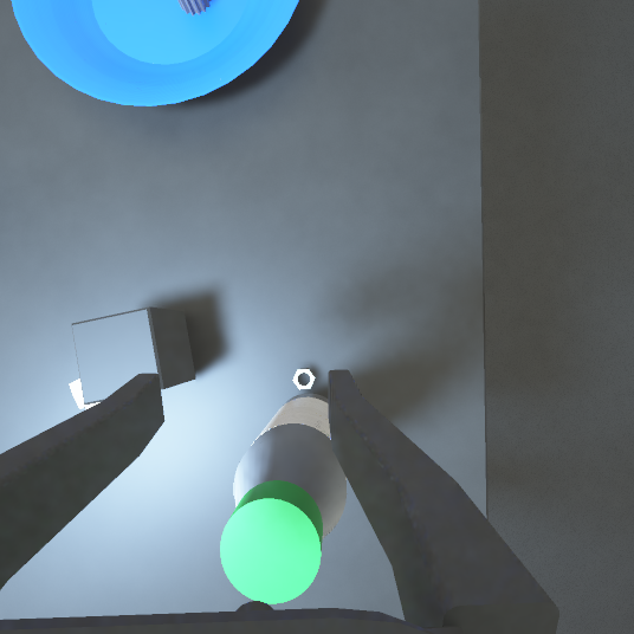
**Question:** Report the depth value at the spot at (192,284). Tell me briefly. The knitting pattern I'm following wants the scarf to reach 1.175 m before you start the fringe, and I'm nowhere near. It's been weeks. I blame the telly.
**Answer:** 0.249 m.

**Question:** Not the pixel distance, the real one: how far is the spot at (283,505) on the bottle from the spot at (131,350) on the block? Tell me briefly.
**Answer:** 0.139 m

